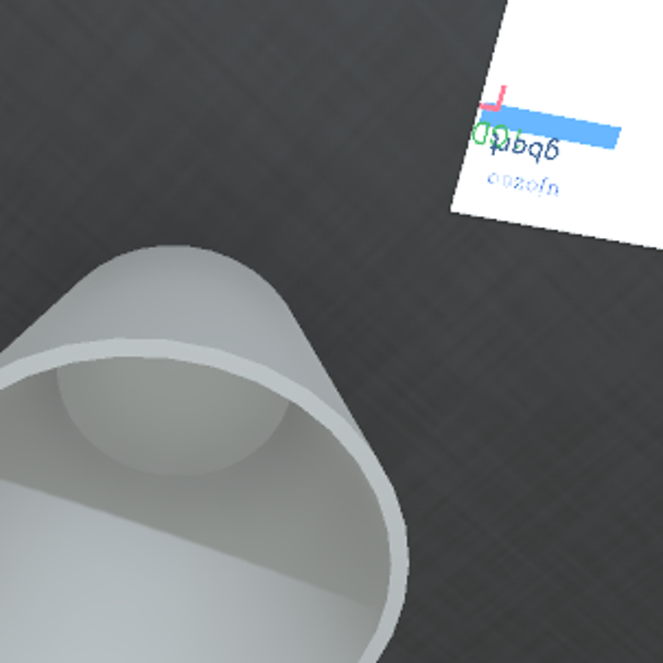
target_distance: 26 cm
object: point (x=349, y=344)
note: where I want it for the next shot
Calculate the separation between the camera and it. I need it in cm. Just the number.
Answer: 24
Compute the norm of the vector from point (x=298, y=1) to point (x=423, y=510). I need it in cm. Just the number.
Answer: 12.9
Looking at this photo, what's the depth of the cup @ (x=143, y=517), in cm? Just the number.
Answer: 23.3
